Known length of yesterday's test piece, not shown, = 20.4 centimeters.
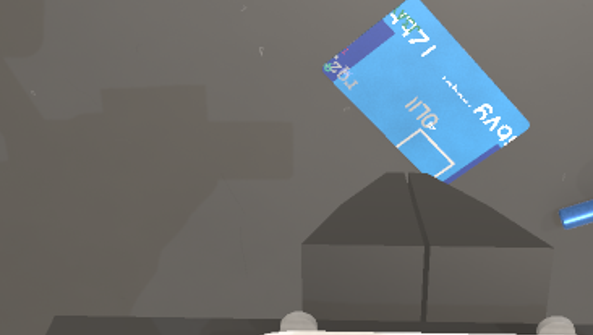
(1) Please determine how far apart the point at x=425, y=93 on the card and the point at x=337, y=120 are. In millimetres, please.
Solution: It comes to 42 mm.
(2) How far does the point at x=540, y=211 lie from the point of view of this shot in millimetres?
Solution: The depth is 428 mm.
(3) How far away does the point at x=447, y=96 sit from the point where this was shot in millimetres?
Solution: Roughly 395 mm from the viewpoint.
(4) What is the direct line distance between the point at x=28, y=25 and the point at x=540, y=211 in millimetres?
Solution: The distance is about 252 mm.
